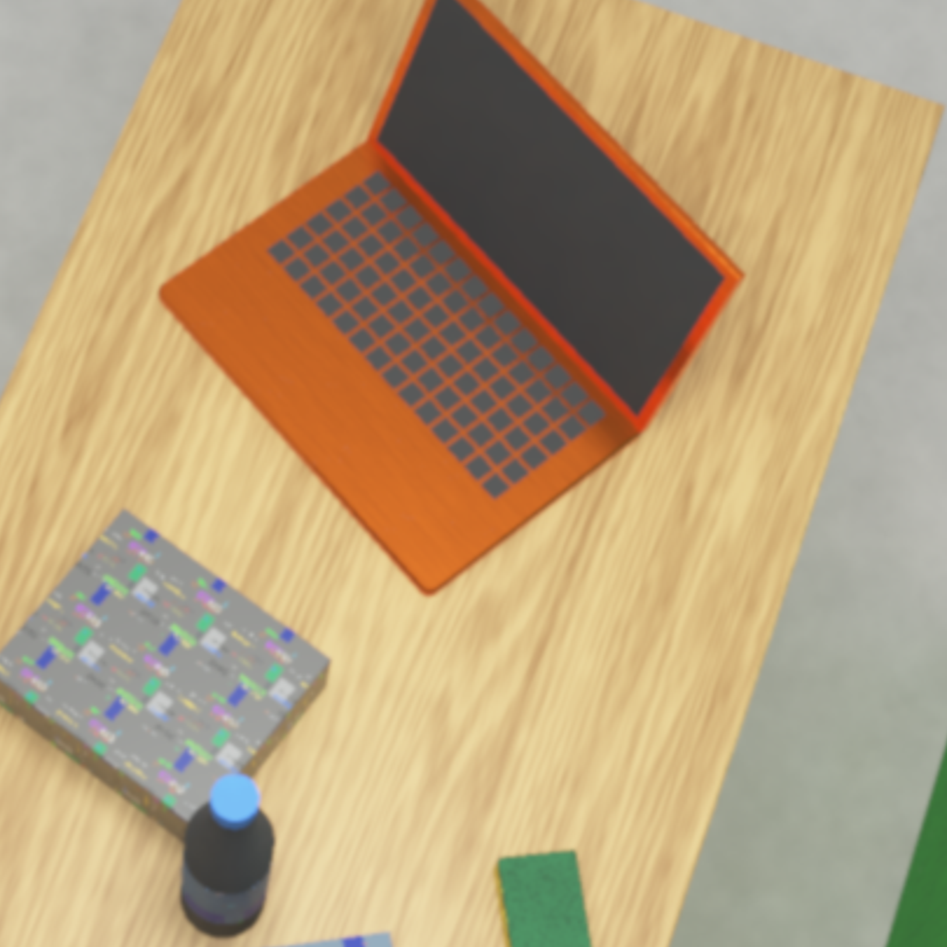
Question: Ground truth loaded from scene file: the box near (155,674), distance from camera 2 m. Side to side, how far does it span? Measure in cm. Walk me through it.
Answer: Distance ≈ 200.0 cm (your figure)
Endpoints: (50, 595), (266, 758)
Size in the image = √((266 - 50)² + (758 - 595)²) = 271 px
Focal length ≈ 2870 px
Physical size = distance × size in the image / focal length = 200.0 × 271 / 2870 = 18.9 cm
